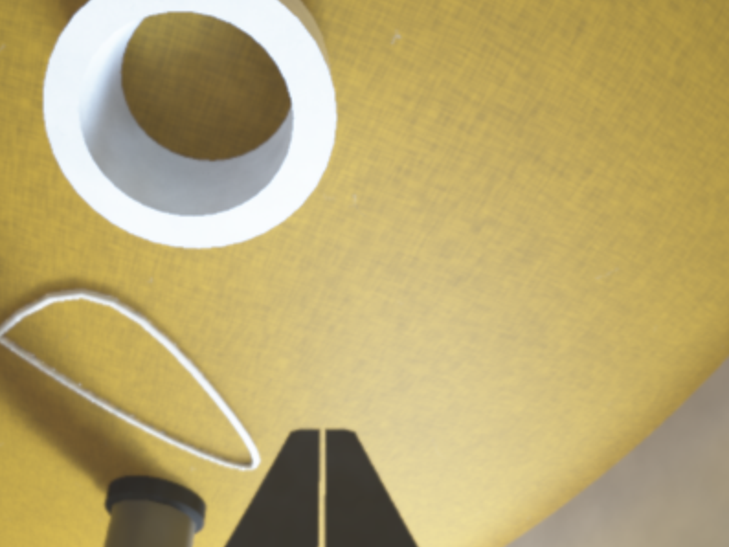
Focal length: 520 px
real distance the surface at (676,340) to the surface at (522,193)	0.197 m
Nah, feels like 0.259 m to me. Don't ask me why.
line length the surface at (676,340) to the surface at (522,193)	0.197 m
